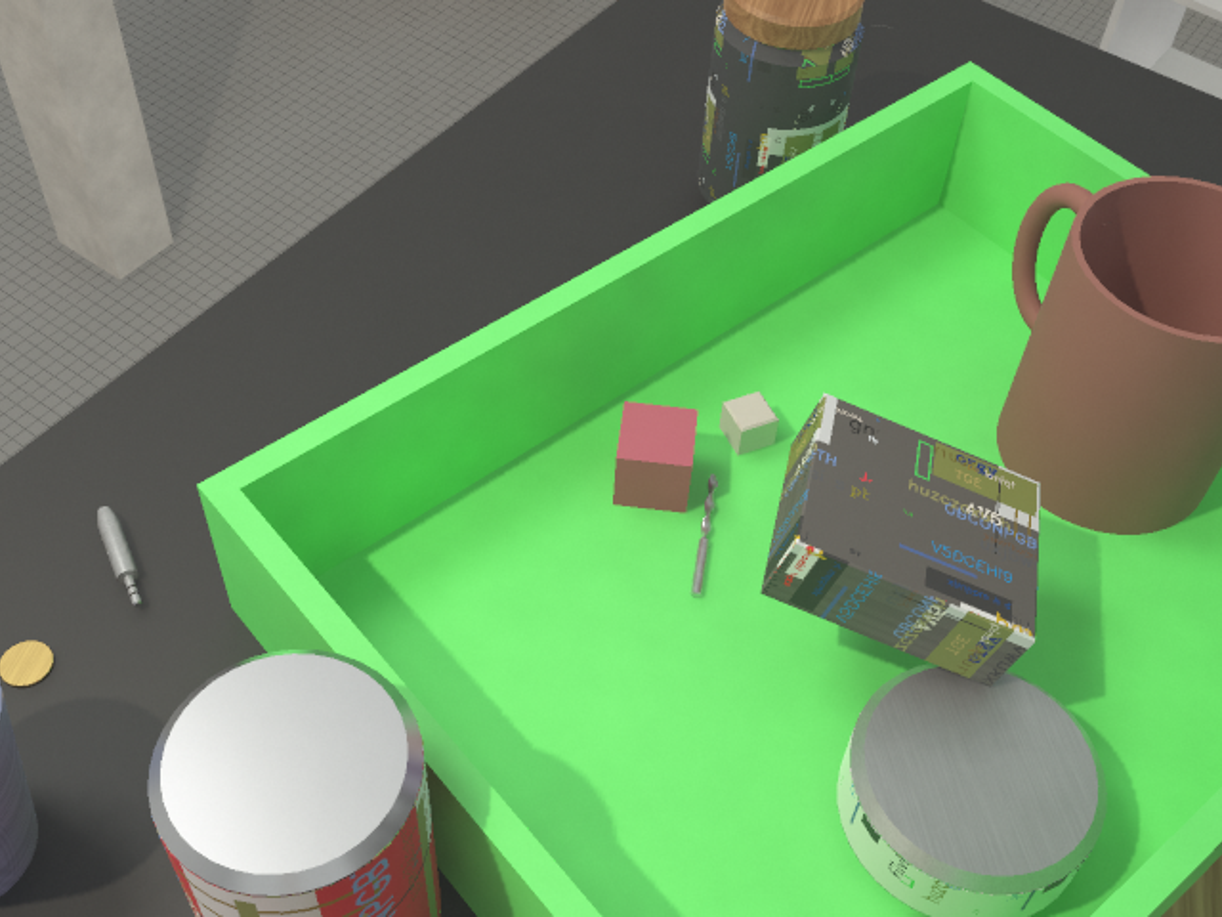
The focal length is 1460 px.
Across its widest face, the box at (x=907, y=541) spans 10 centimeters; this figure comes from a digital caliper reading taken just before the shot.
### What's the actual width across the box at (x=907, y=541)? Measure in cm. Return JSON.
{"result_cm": 10}

